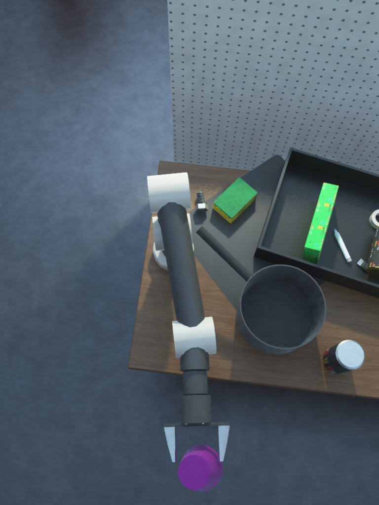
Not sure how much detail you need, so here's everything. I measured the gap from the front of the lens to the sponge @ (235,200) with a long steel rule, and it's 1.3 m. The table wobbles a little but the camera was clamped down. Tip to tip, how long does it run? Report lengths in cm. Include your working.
Depth = 130.0 cm (your figure)
Opposite edges: (220, 214), (249, 185)
Size in the image = √((249 − 220)² + (214 − 185)²) = 41 px
Focal length ≈ 510 px
Real size = depth × size in the image / focal length = 130.0 × 41 / 510 = 10.5 cm
